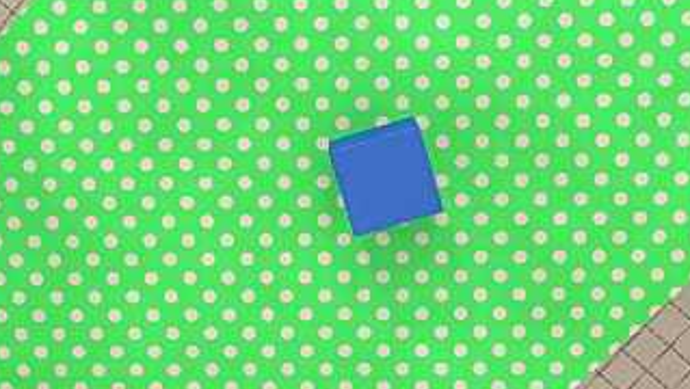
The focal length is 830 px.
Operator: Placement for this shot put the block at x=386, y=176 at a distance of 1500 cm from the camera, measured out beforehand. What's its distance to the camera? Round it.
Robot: It looks closer to 36 cm, so I'd double-check that 1500 cm.
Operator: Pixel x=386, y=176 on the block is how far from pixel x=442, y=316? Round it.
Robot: 9 cm
